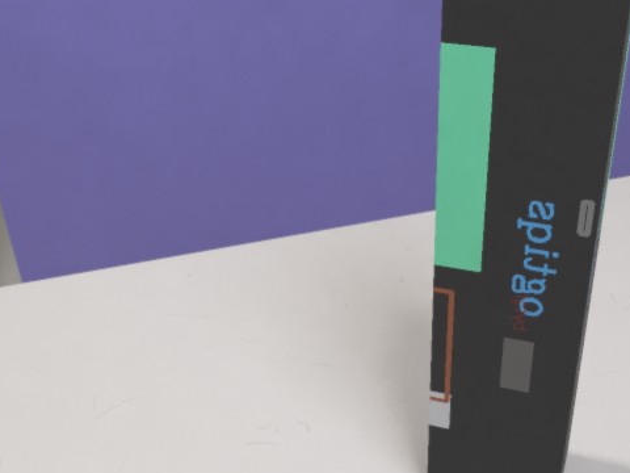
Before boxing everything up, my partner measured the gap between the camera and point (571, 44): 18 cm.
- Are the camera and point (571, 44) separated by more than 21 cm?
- no
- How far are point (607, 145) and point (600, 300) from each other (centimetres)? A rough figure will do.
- In the real scene, point (607, 145) and point (600, 300) are separated by 15 cm, point to point.
